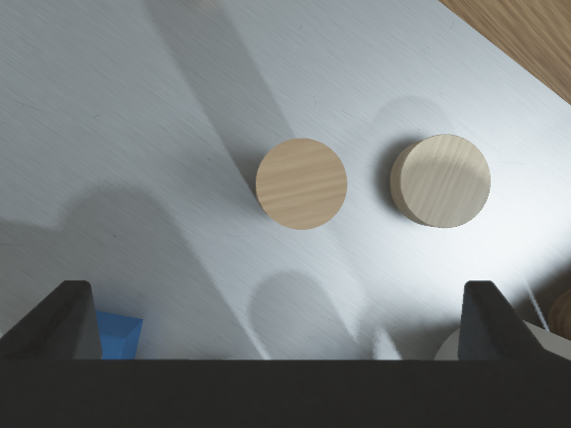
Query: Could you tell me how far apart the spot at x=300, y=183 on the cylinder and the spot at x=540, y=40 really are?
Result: 18.7 centimetres.
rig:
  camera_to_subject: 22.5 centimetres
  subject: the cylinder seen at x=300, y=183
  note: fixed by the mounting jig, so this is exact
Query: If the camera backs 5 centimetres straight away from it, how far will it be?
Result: 27.5 centimetres.
